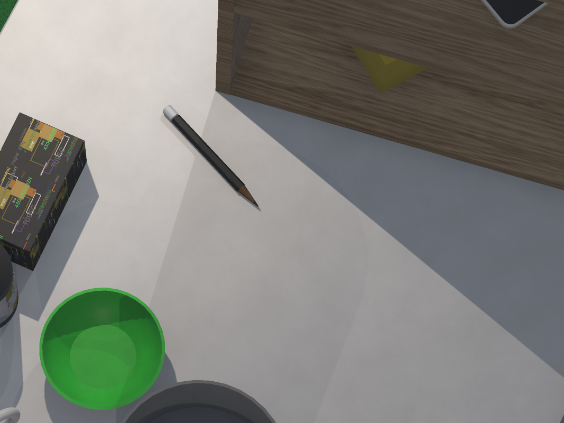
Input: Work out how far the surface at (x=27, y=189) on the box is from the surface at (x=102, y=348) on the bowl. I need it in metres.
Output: 0.17 m
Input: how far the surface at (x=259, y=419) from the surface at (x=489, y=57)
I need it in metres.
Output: 0.41 m
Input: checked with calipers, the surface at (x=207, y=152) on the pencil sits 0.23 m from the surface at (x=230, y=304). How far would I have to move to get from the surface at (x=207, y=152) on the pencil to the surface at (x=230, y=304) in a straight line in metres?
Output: 0.23 m
